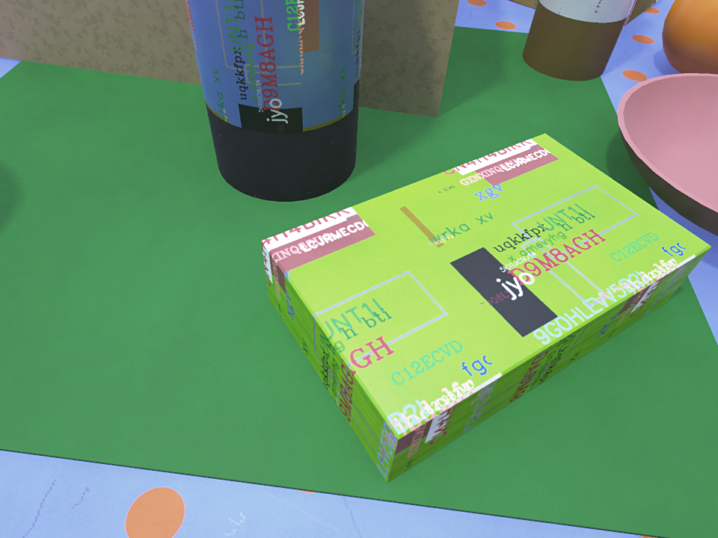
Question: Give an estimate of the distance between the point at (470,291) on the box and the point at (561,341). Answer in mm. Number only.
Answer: 33

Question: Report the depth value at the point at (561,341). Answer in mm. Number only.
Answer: 164

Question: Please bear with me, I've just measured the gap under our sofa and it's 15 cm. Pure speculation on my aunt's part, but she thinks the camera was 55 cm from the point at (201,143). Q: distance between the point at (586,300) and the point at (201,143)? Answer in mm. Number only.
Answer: 217

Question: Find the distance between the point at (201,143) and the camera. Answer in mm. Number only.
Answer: 283

